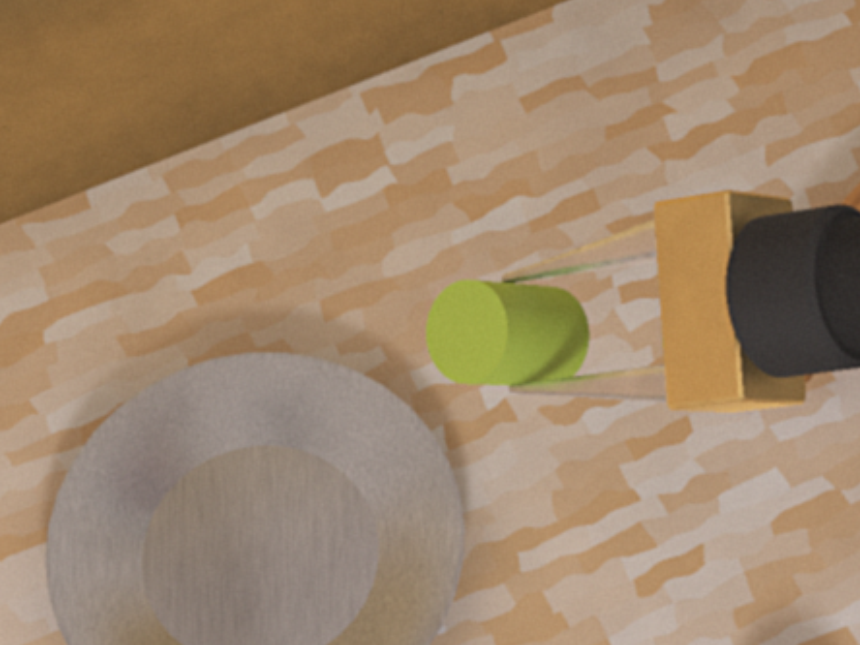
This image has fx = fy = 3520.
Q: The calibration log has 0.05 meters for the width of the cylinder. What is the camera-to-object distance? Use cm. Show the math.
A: Physical size ≈ 5.0 cm (given)
Edges: (507, 283), (507, 384)
Apparent size = 384 - 283 = 101 px
Depth = focal length * physical size / apparent size = 3520 * 5.0 / 101 = 174.3 cm
